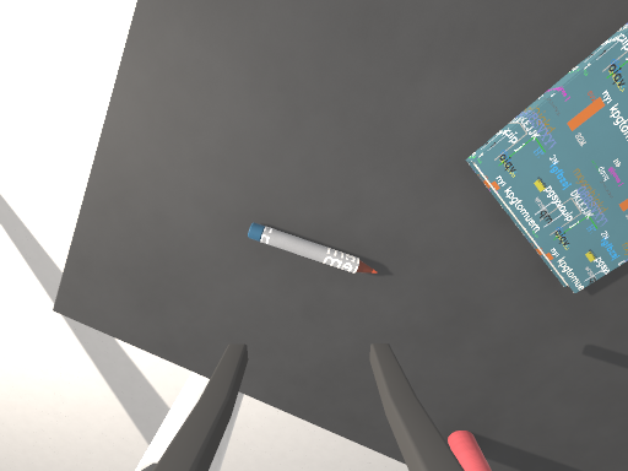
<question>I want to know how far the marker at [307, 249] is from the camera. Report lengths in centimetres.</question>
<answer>20.4cm</answer>
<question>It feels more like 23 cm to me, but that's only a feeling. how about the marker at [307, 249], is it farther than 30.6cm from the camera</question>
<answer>Nope</answer>
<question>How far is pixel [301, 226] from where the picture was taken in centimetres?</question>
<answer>21.2cm</answer>
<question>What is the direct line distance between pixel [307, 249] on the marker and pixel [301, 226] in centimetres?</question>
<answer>2cm</answer>
